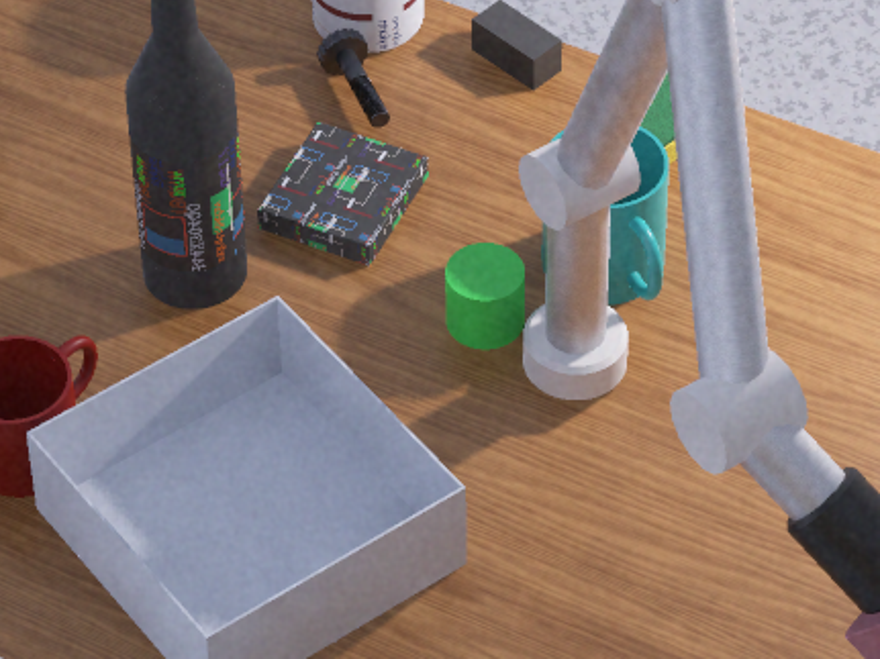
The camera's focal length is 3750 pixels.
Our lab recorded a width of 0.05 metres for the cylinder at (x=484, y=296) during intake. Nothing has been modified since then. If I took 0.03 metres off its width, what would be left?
Going by the figure you gave, it's 0.02 metres.
